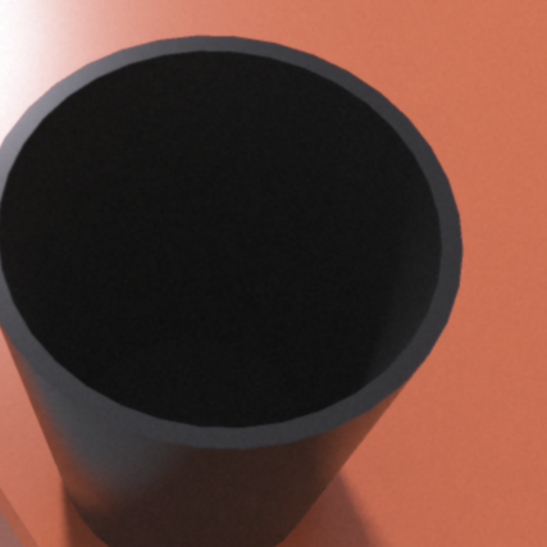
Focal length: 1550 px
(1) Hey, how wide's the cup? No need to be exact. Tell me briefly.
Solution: Looks like 7 centimeters.
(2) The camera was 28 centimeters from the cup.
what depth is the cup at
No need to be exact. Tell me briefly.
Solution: According to the information above, 28 centimeters.
